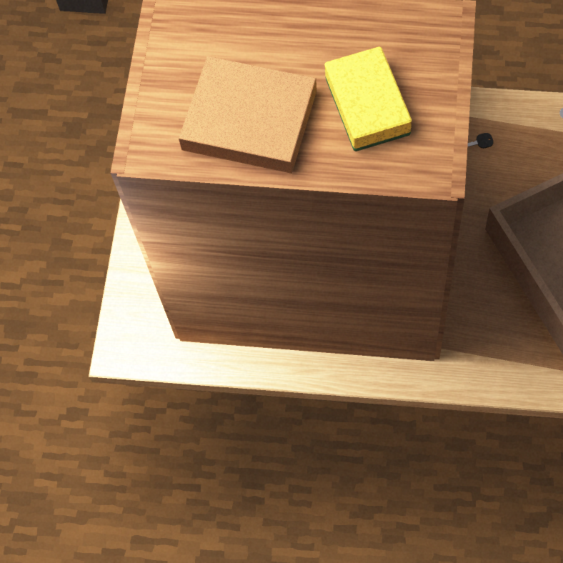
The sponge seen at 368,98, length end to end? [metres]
0.11 metres
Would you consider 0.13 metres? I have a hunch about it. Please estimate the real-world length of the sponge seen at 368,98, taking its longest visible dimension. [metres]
0.11 metres
